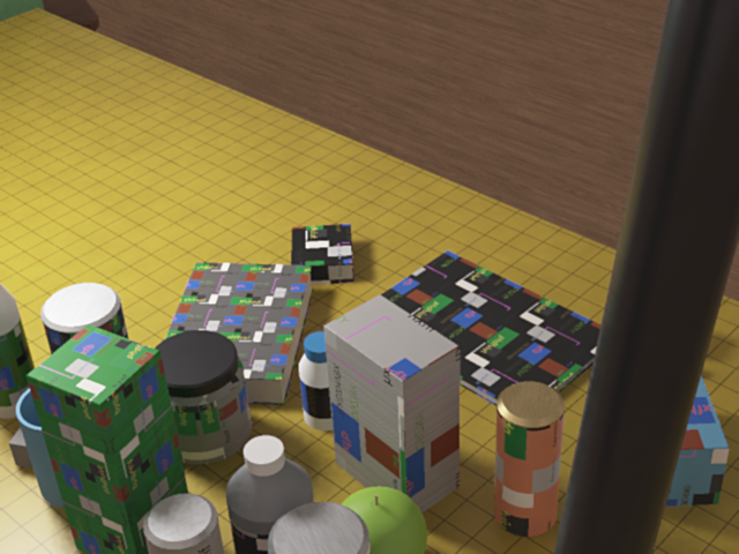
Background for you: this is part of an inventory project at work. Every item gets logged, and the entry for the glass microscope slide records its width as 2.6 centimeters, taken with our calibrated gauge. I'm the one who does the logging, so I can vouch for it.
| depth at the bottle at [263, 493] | 85.8 centimeters |
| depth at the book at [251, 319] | 116.6 centimeters |
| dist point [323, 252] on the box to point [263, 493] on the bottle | 45.2 centimeters |
